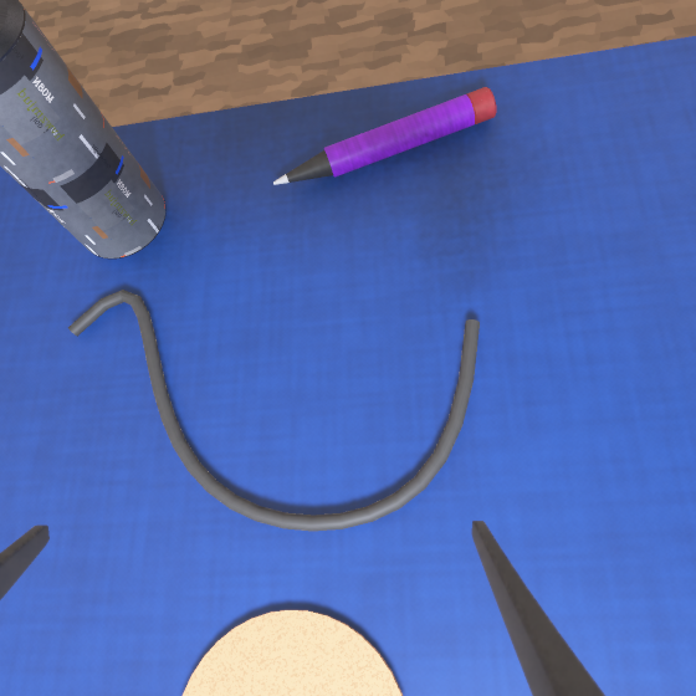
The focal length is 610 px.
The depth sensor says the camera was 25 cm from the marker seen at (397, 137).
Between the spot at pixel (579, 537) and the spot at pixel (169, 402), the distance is 14.9 cm.
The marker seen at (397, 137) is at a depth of 25 cm.
